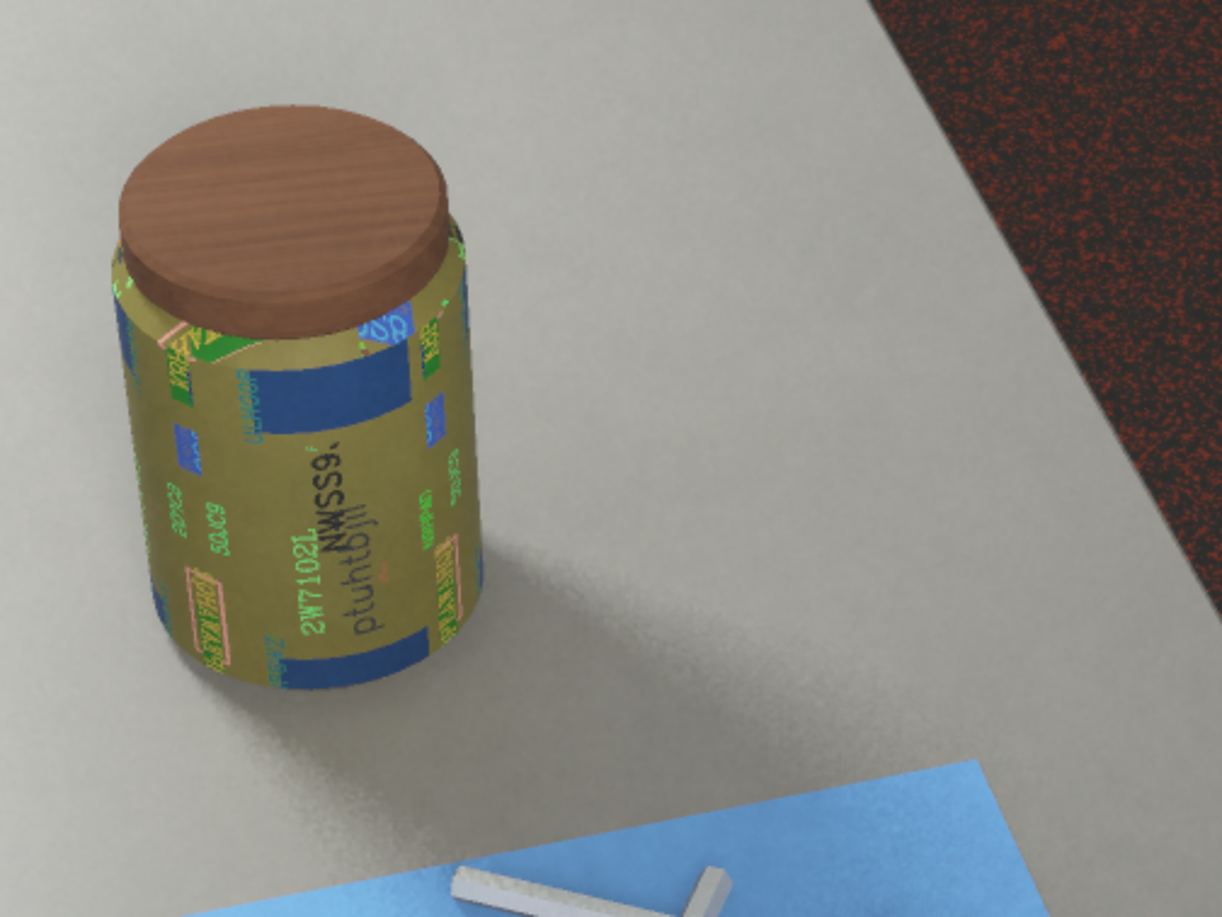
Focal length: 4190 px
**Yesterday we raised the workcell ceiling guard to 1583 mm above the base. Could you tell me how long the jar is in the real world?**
Around 151 mm.

